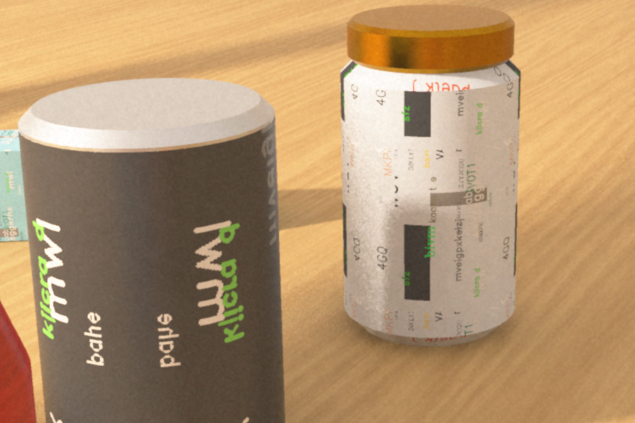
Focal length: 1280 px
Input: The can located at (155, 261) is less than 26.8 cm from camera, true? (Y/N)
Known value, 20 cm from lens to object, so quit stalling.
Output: Y
